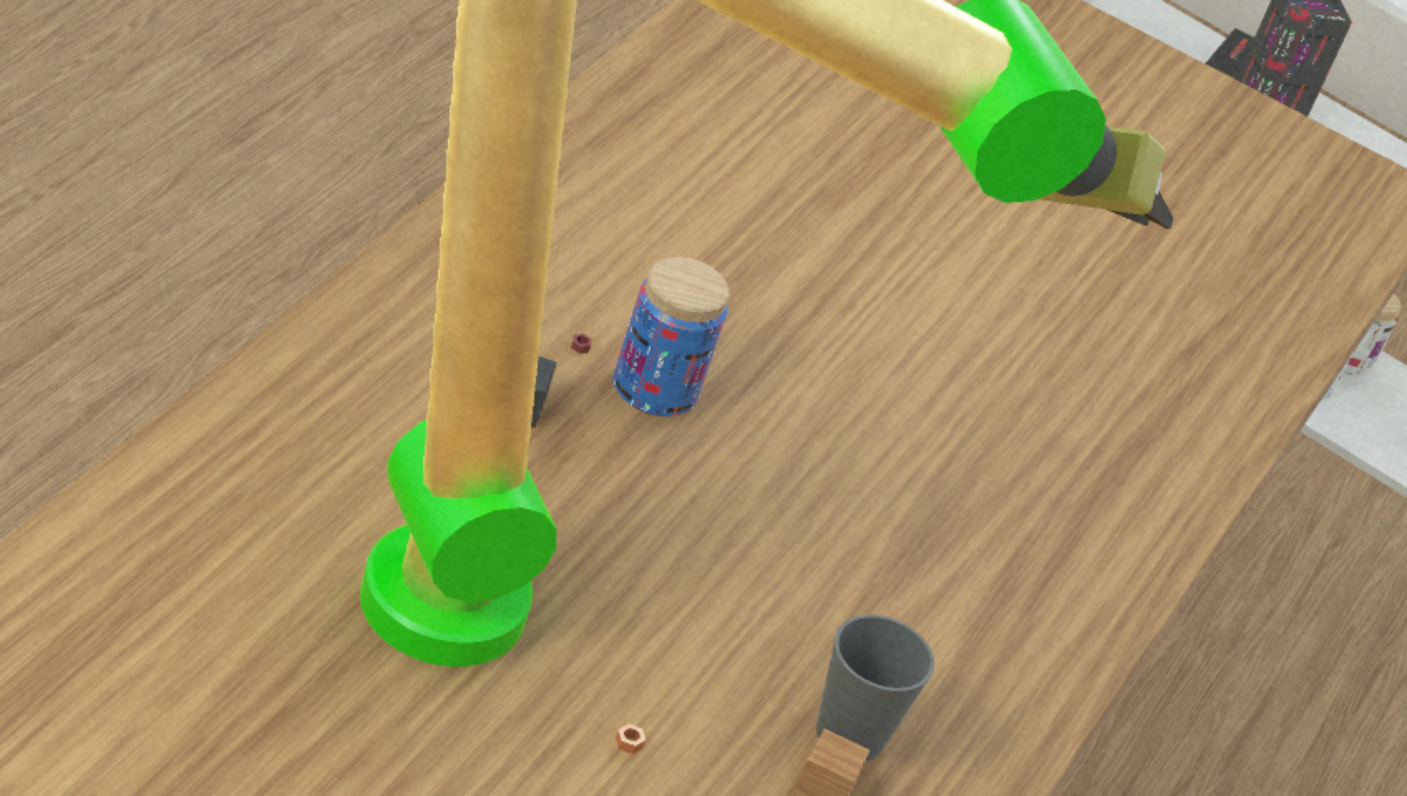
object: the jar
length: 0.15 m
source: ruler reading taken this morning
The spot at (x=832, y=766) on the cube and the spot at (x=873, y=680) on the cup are 0.12 m apart.
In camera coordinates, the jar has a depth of 2.89 m.
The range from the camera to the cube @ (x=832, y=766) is 2.61 m.
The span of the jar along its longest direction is 0.15 m.
